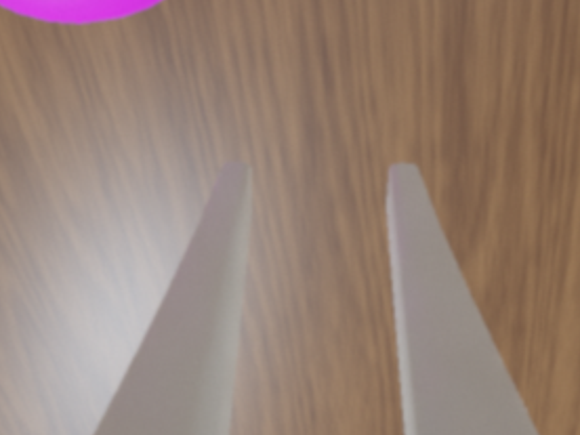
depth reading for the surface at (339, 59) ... 202 mm
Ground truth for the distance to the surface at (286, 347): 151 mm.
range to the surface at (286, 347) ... 151 mm
